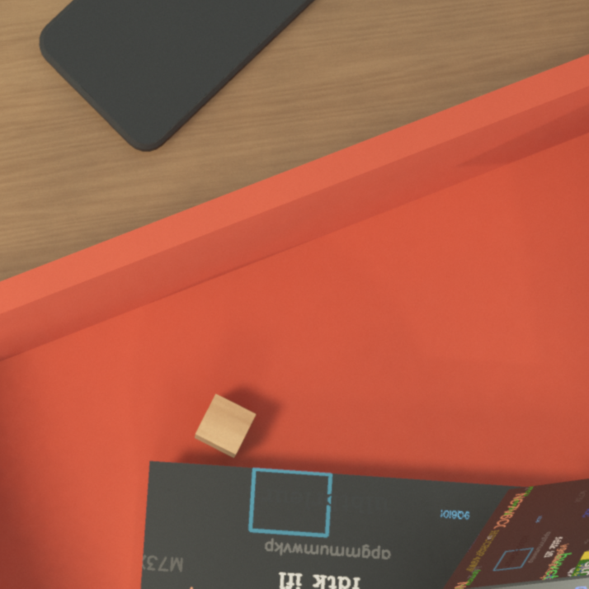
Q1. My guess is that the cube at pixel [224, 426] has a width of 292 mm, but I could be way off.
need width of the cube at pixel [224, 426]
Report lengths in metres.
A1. 0.018 meters

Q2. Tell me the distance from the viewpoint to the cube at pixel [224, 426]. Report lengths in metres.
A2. 0.954 meters

